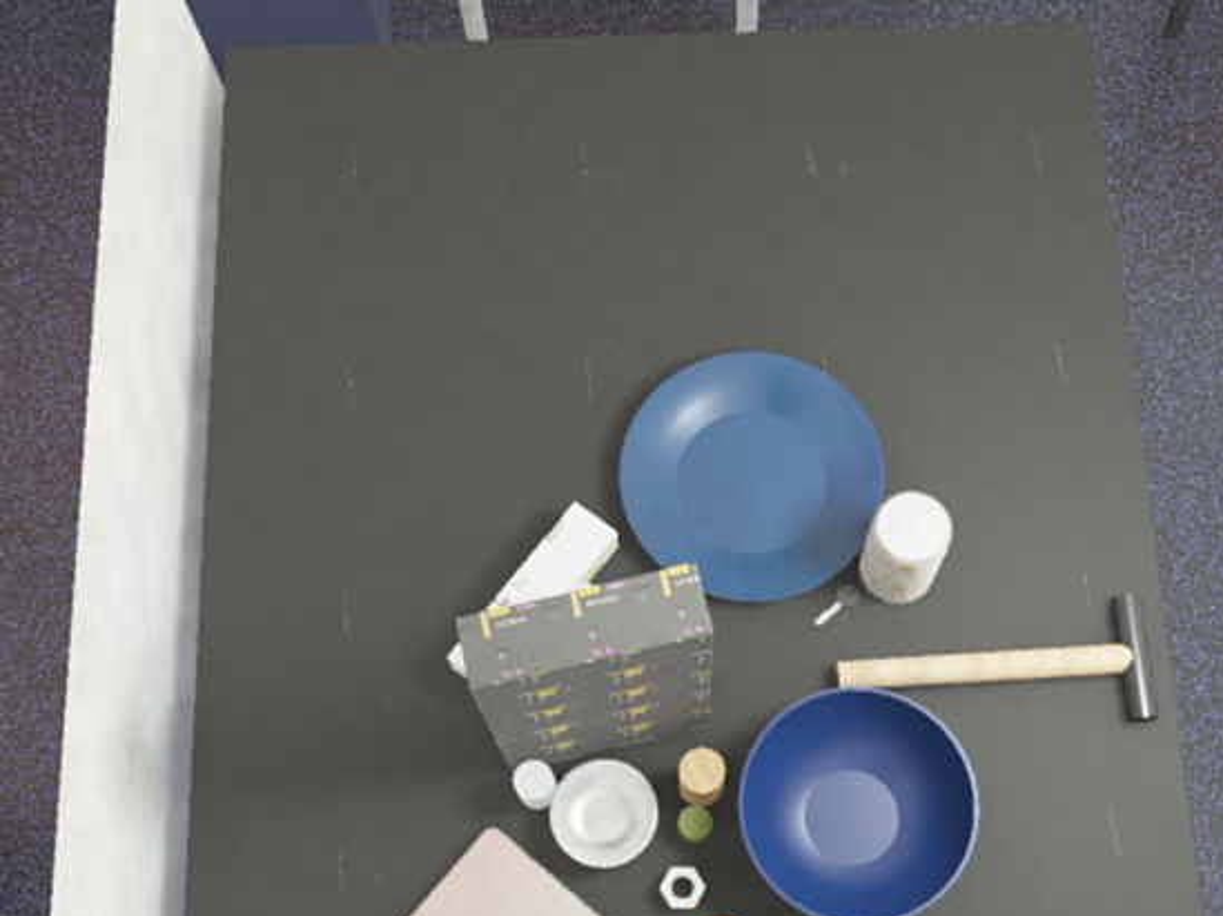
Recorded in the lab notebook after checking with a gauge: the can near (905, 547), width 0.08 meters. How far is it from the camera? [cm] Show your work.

Actual size ≈ 8.0 cm (from the question)
Edge pixels: (870, 535), (942, 559)
Apparent size = √((942 - 870)² + (559 - 535)²) = 76 px
Focal length ≈ 1750 px
Depth = focal length · actual size / apparent size = 1750 · 8.0 / 76 = 184.2 cm
